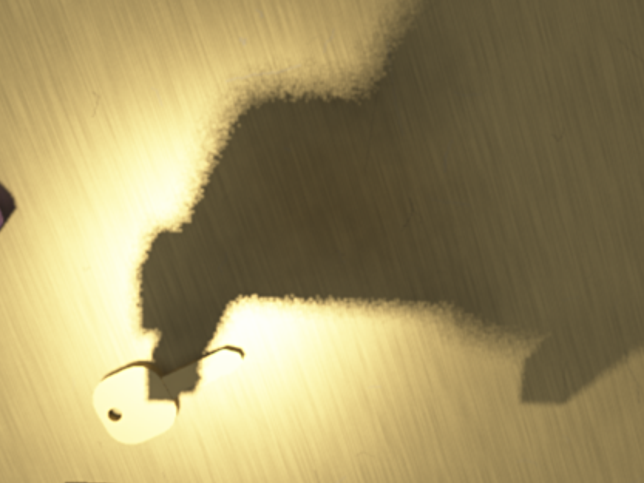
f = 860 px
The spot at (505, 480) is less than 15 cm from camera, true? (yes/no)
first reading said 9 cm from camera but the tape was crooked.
no

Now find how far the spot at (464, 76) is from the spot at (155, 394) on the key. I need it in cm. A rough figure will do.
11 cm

